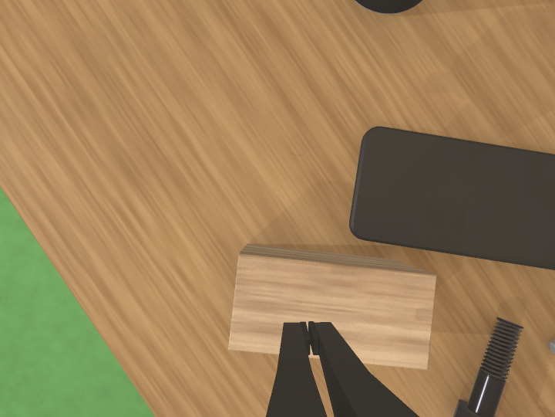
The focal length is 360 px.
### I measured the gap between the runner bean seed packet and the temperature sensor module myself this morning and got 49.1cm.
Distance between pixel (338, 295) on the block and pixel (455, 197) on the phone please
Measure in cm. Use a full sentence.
The Euclidean distance from pixel (338, 295) on the block to pixel (455, 197) on the phone measures 11.6cm.

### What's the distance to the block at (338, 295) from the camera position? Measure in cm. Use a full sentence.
Relative to the camera, the block at (338, 295) sits at a depth of 17.7cm.

